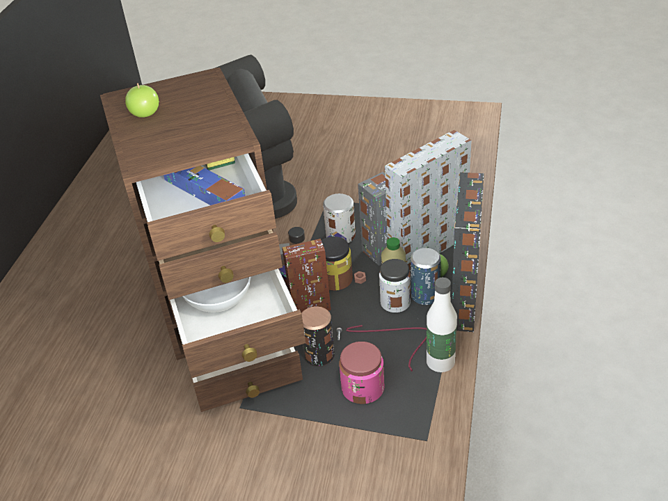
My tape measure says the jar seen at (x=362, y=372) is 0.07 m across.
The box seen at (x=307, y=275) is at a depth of 1.46 m.
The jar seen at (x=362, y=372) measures 0.07 m across.
